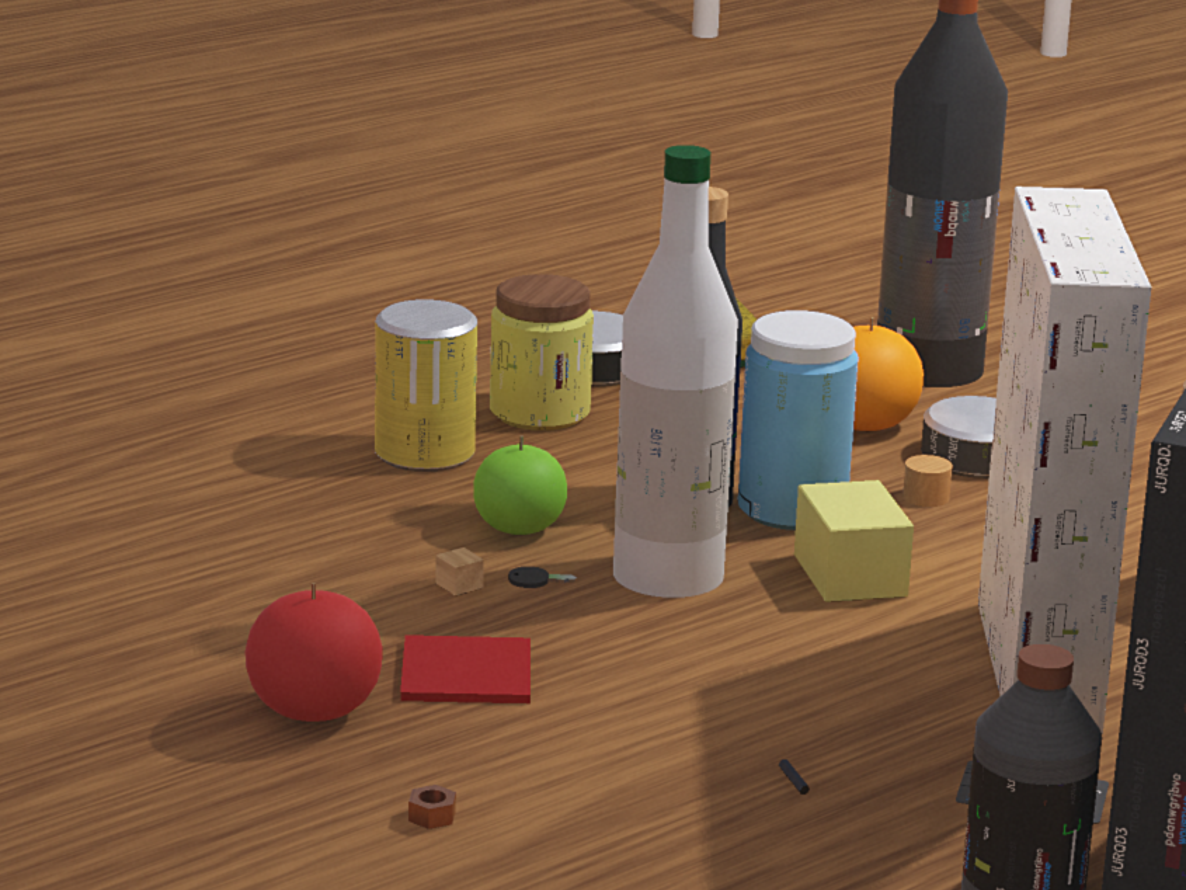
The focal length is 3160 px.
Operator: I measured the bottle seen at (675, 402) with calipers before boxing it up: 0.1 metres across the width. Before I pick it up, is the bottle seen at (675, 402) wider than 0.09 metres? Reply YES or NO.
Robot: YES
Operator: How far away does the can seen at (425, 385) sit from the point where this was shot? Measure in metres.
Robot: 3.04 metres
